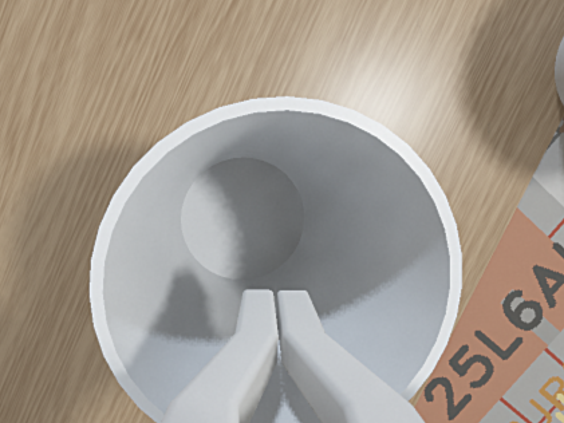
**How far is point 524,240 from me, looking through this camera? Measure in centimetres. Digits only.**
24.1

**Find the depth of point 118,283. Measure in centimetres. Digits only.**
11.1

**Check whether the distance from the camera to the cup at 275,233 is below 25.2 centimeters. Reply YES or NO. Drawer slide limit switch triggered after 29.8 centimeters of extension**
YES.

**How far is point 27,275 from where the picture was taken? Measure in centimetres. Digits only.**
19.5

